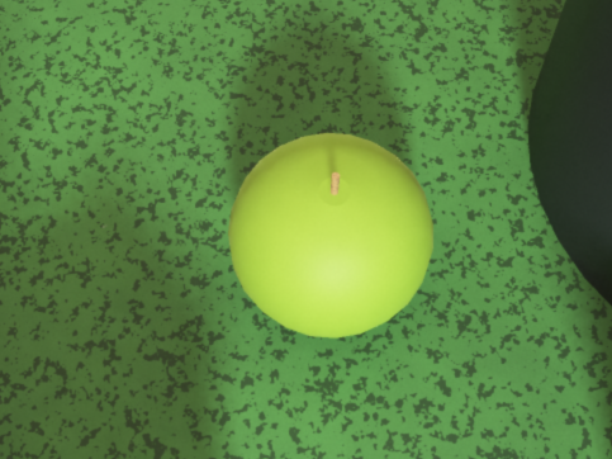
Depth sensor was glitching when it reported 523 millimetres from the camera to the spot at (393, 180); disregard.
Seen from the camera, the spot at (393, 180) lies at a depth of 305 millimetres.
